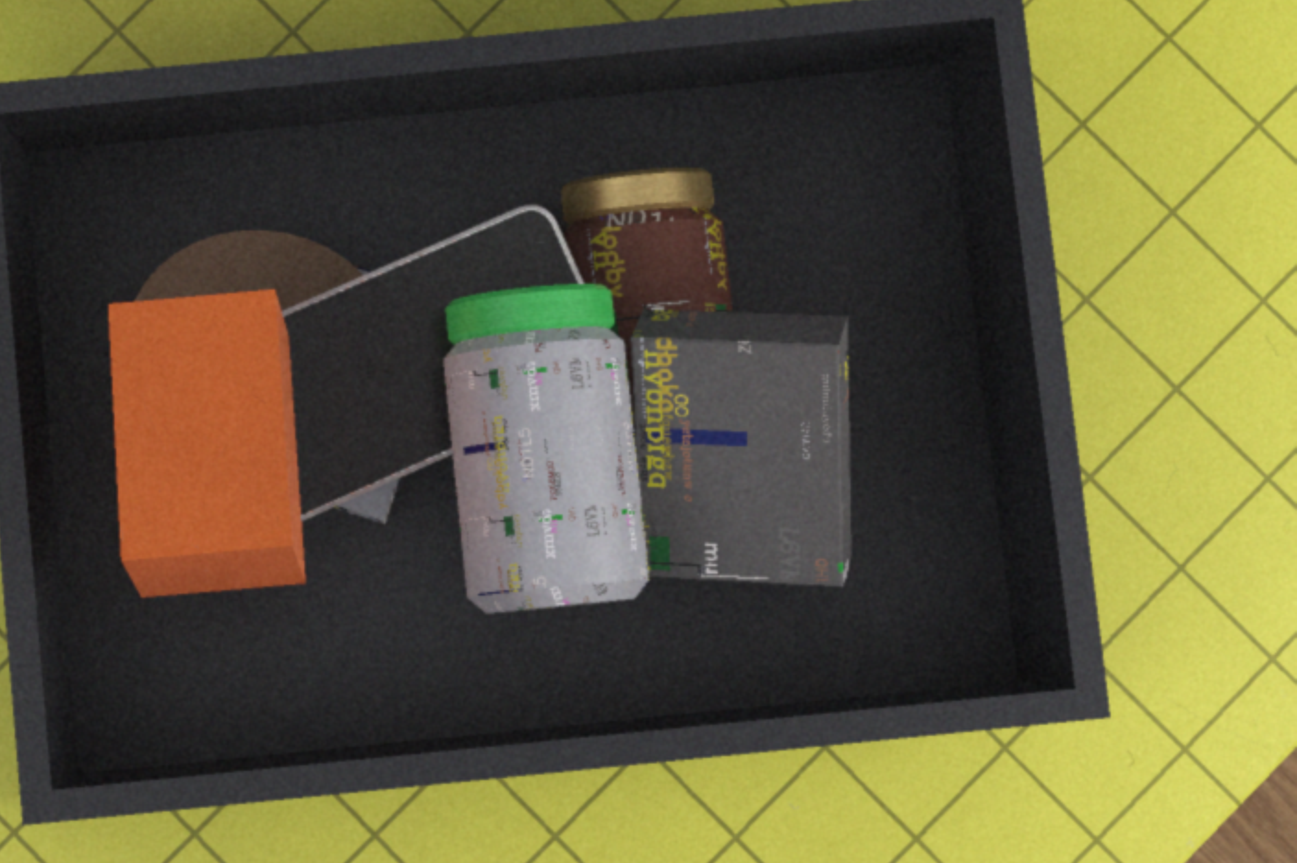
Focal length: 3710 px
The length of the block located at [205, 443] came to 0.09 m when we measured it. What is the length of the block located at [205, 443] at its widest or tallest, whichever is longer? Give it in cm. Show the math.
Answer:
Physical span ~ 9.0 cm (your figure)
Answer: 9.0 cm
